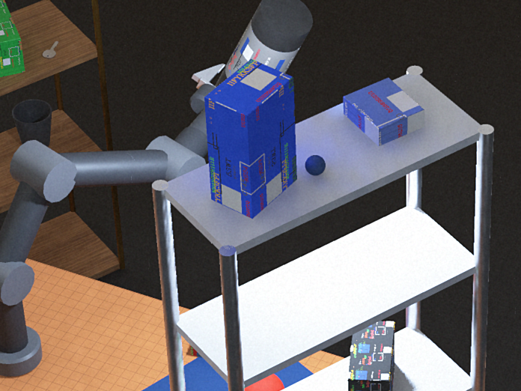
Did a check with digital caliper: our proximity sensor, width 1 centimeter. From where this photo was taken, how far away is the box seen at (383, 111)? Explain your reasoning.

Real size: about 7.9 cm
Opposite edges: (355, 124), (412, 99)
Size in the image = sqrt((412 - 355)^2 + (124 - 99)^2) = 62 px
Focal length: about 2480 px
Depth = focal length * real size / size in the image = 2480 * 7.9 / 62 = 316.0 cm
